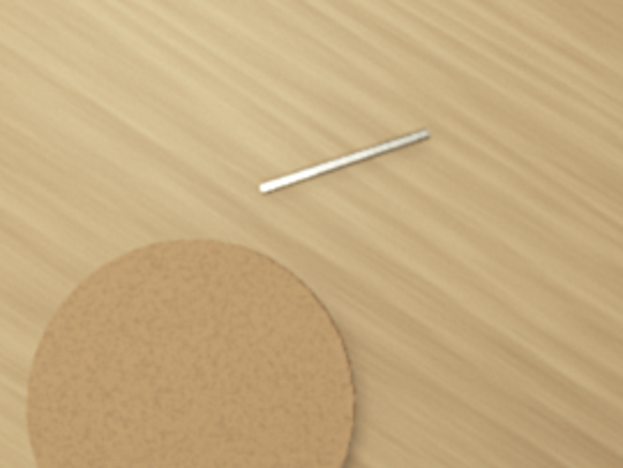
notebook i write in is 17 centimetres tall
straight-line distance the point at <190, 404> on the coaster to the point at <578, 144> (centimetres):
12.3
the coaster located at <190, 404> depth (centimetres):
27.5
